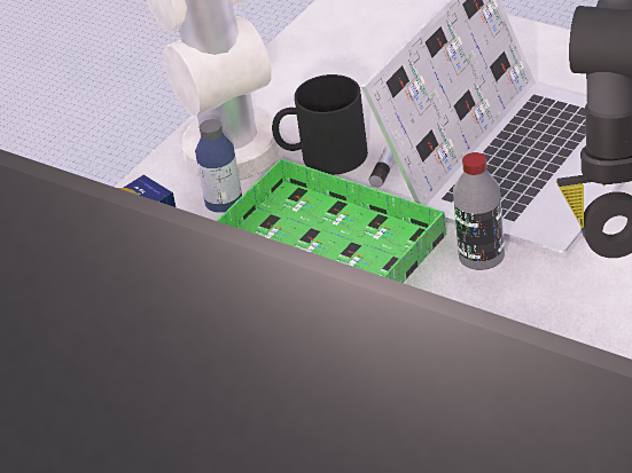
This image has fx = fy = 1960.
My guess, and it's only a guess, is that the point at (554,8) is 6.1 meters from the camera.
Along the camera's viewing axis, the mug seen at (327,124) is 2.7 meters out.
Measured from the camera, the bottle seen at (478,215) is 2.5 meters away.
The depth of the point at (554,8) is 4.3 meters.
